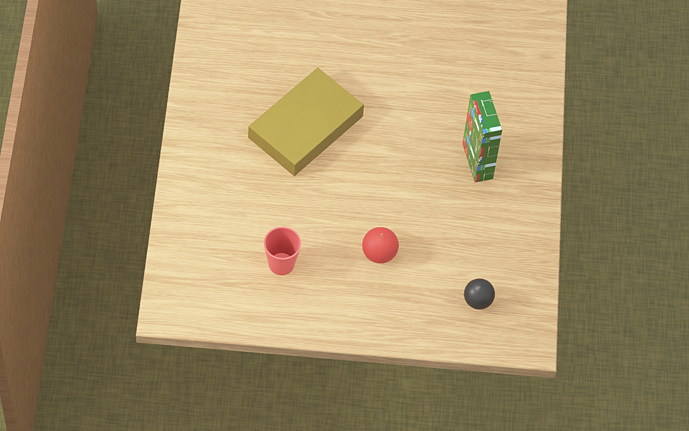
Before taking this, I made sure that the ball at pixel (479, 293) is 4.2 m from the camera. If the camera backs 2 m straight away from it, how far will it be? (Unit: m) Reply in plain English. Going by the figure you gave, it's 6.2 m.
